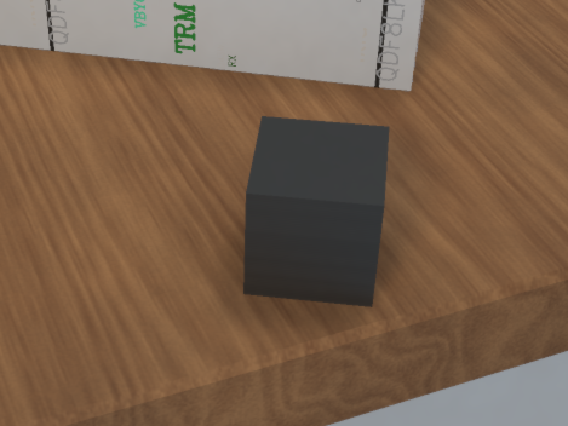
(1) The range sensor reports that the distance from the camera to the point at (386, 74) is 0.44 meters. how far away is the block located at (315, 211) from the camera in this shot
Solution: about 0.332 meters
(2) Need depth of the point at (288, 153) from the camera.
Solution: about 0.346 meters
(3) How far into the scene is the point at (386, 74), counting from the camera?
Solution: 0.44 meters
